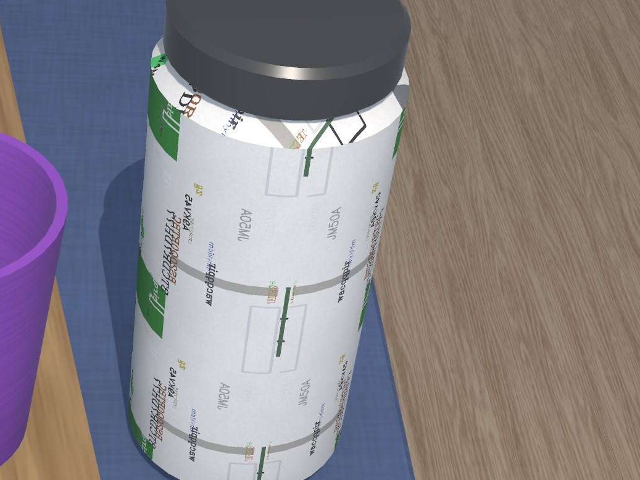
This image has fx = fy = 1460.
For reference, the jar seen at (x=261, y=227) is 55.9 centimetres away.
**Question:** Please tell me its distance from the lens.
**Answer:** Depth: 55.9 centimetres.

